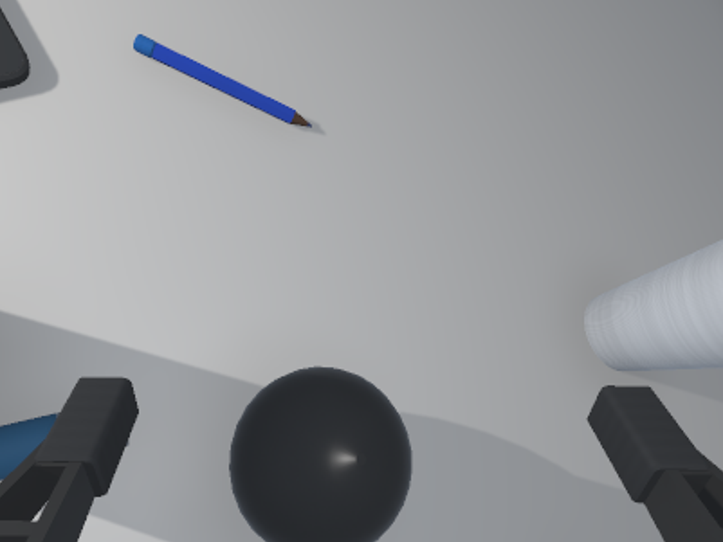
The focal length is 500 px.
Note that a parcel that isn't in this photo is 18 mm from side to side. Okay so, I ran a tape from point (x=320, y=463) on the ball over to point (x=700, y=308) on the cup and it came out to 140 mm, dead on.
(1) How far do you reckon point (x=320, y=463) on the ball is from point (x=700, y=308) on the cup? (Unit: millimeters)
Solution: 140 mm
